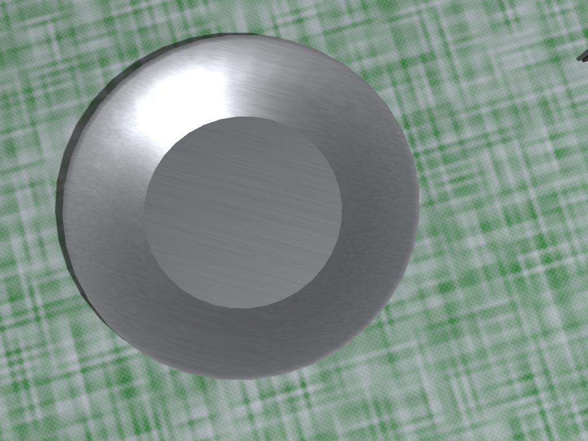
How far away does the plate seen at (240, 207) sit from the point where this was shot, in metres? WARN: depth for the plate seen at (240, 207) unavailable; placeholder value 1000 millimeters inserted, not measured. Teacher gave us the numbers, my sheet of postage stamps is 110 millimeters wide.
0.801 metres
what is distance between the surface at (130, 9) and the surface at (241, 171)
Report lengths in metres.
0.11 metres
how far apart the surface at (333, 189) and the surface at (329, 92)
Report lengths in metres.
0.049 metres
